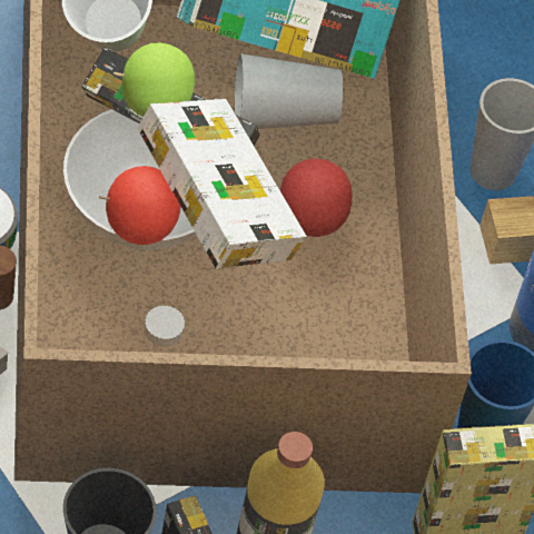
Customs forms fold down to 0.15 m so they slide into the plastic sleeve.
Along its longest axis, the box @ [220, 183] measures 0.18 m.
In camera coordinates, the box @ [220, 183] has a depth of 2.57 m.
